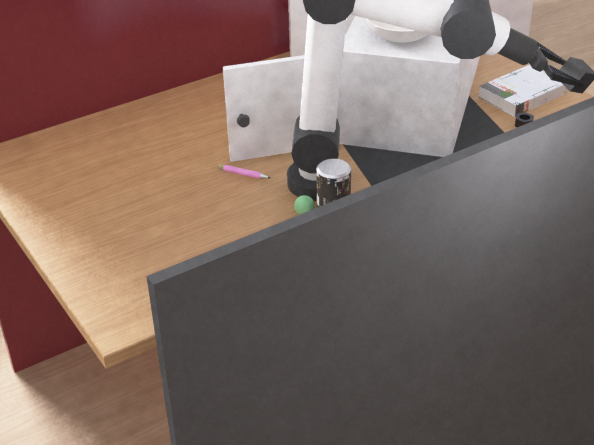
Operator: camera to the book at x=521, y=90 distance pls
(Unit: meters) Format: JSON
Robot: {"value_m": 2.31}
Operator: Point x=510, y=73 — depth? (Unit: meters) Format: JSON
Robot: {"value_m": 2.37}
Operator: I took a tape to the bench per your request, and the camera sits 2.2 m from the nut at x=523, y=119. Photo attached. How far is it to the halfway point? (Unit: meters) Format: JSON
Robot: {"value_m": 1.1}
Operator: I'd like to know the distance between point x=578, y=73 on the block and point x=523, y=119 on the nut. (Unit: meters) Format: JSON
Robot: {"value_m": 0.38}
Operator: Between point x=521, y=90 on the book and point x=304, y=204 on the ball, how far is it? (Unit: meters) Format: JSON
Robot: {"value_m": 0.65}
